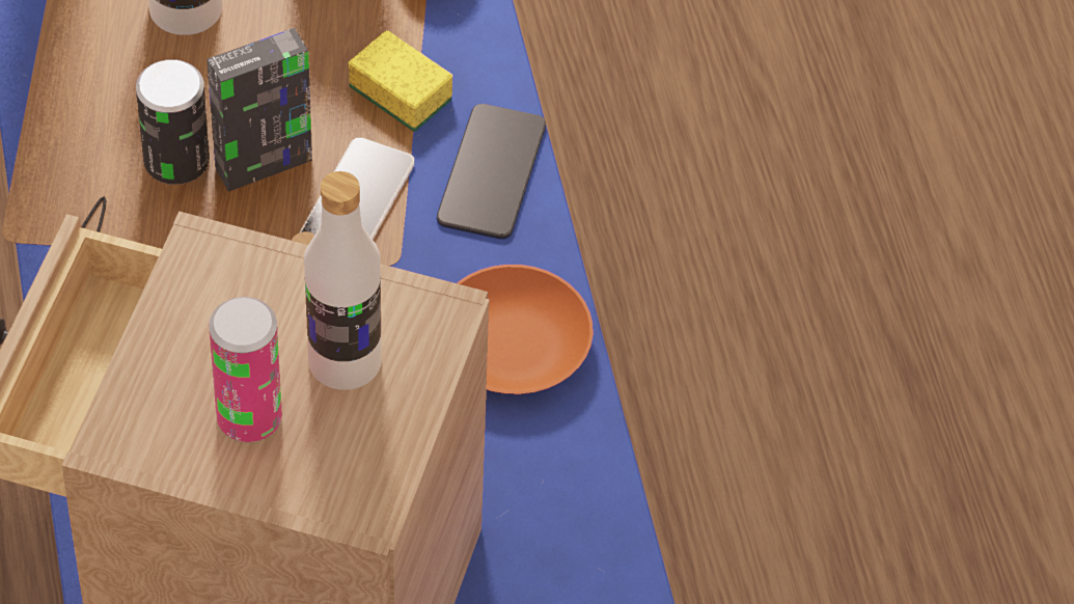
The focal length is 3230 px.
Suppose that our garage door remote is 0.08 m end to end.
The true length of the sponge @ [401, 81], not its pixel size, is 0.1 m.
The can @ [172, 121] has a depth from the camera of 3.12 m.
